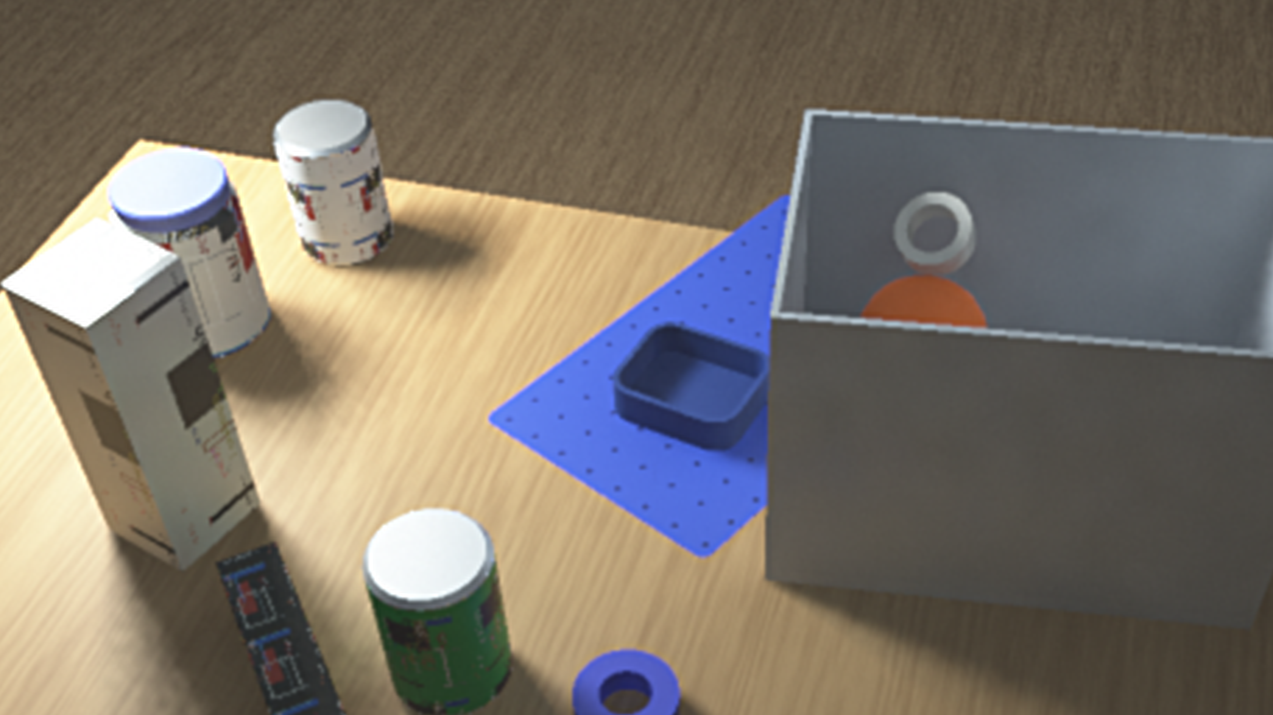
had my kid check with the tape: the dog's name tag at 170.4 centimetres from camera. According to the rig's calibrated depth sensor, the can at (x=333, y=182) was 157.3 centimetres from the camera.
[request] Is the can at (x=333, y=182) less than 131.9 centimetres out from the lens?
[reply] no
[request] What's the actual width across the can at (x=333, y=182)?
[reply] about 9.8 centimetres
